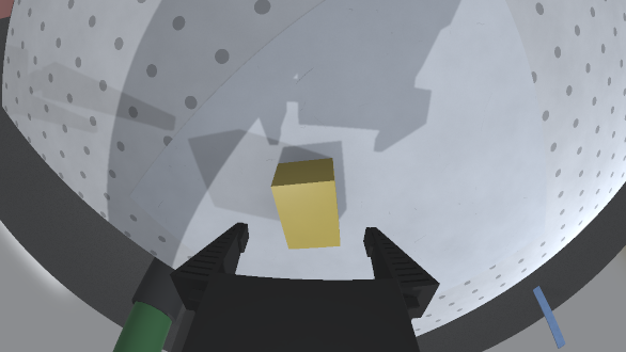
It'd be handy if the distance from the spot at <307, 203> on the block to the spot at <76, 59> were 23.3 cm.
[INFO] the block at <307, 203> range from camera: 16 cm
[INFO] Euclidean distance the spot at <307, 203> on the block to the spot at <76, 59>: 23.8 cm
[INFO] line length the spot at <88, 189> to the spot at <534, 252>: 58.5 cm
